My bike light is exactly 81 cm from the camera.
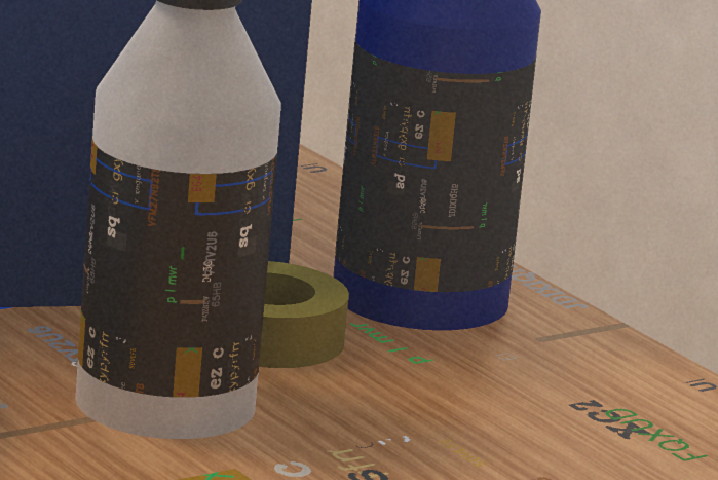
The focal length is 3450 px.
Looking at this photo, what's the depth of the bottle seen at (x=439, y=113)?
It's about 122.8 cm away.
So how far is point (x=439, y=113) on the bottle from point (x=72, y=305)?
Close to 15 cm.
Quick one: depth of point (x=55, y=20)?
Approximately 120.6 cm.
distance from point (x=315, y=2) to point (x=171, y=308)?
The distance is about 73.8 cm.
